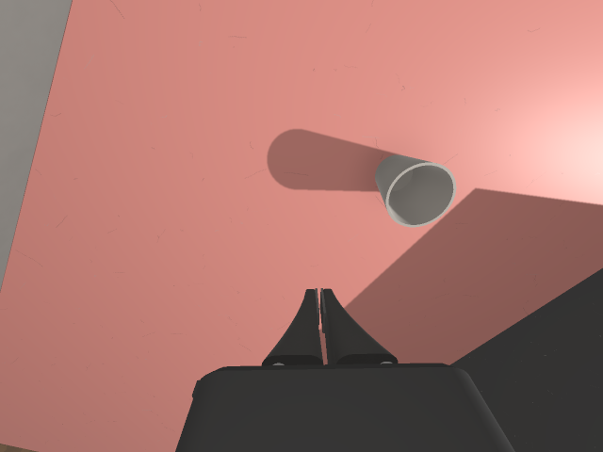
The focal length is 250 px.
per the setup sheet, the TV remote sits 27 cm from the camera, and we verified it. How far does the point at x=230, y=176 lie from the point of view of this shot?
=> roughly 34.1 cm
